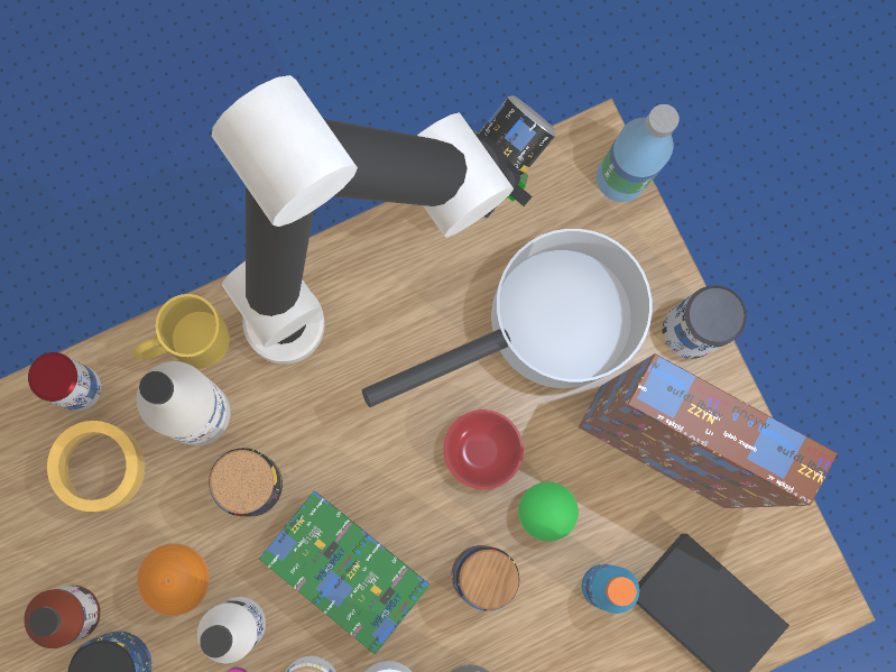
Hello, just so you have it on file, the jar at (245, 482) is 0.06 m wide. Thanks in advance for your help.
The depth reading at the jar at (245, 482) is 1.08 m.
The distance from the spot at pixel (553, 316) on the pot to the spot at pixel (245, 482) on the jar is 0.31 m.
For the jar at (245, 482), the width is 0.06 m.
